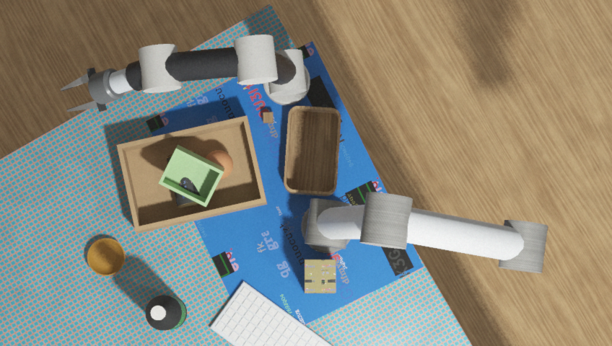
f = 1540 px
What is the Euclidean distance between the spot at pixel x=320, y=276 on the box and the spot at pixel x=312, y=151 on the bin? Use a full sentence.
A string stretched from the spot at pixel x=320, y=276 on the box to the spot at pixel x=312, y=151 on the bin would measure 0.35 metres.
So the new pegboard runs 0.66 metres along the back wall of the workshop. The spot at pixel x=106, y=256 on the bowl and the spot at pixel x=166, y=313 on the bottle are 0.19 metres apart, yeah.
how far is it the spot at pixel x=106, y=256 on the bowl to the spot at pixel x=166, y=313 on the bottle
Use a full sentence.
A straight line from the spot at pixel x=106, y=256 on the bowl to the spot at pixel x=166, y=313 on the bottle would be 0.19 metres long.
